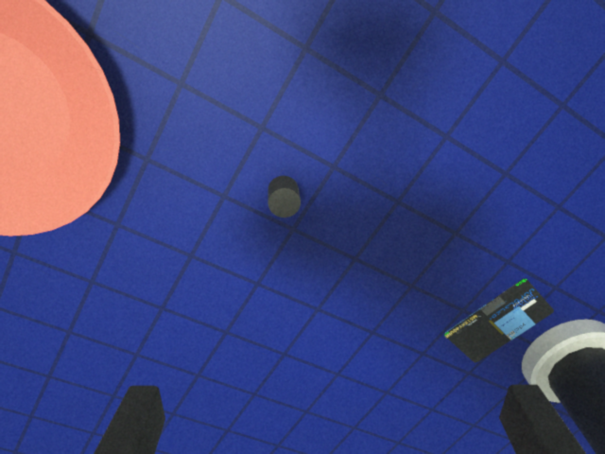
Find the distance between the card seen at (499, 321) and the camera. Its depth is about 39.7 cm.
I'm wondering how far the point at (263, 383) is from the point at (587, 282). Roughly 30.1 cm.
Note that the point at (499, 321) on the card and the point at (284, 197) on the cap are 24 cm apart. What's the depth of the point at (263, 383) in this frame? 41.8 cm.
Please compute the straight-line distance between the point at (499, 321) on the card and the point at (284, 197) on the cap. It comes to 24 cm.
